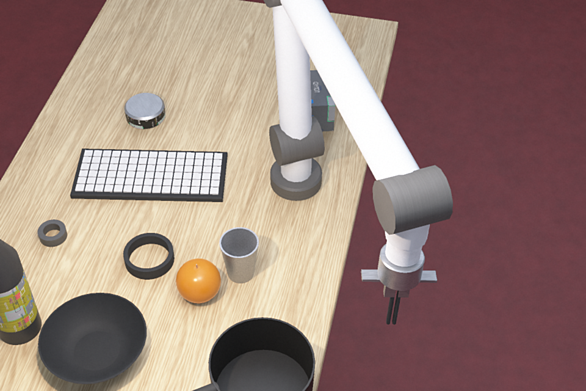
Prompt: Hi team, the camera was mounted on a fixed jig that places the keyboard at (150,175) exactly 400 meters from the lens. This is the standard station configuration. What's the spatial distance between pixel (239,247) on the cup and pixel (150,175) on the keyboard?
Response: That's roughly 0.28 meters.

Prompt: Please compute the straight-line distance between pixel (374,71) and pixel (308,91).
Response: About 0.45 meters, straight-line.

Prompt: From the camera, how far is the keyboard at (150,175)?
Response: It looks closer to 1.81 meters, so I'd double-check that 400 meters.

